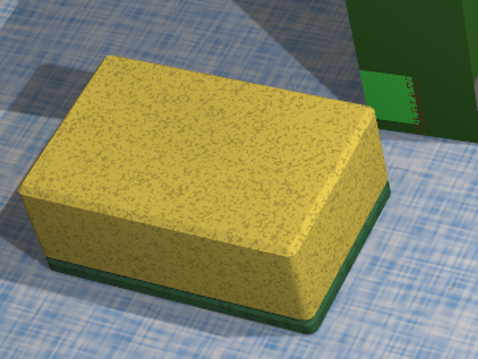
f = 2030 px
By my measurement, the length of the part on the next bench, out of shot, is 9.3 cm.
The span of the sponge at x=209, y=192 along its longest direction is 10.4 cm.
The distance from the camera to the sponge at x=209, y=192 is 60.7 cm.
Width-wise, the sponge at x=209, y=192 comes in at 7.1 cm.
